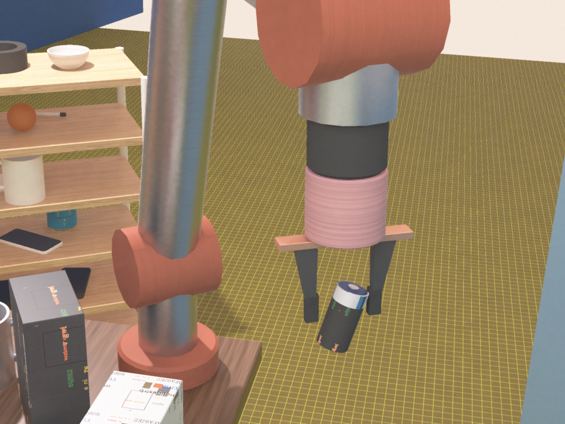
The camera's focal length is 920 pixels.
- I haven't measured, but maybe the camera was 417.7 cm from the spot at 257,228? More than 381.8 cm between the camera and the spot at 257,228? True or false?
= False
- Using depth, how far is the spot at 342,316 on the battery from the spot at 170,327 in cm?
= 39.9
